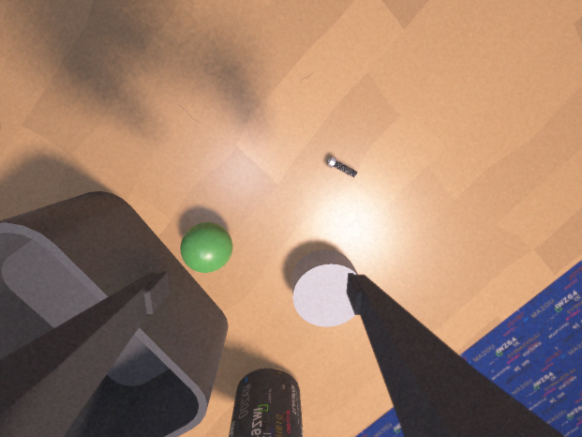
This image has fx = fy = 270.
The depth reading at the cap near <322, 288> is 22.2 cm.
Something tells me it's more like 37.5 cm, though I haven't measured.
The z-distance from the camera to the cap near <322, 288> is 22.2 cm.
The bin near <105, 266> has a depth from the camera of 17 cm.
